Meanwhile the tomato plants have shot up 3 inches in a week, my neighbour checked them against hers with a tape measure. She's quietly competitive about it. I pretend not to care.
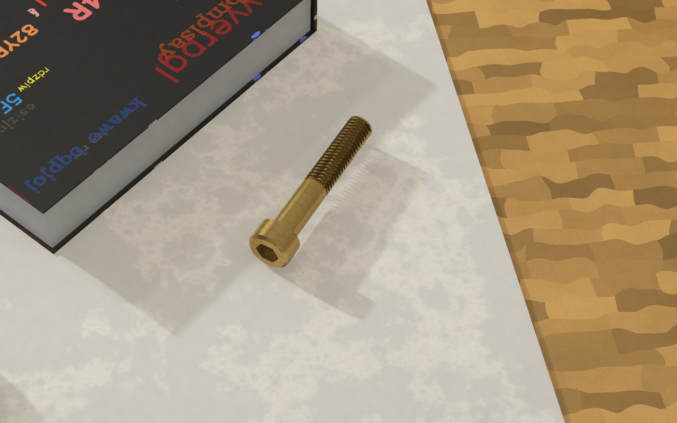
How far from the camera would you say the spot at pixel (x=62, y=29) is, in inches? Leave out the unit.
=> 22.2
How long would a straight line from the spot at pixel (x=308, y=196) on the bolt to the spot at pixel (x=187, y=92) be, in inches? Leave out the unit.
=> 2.8
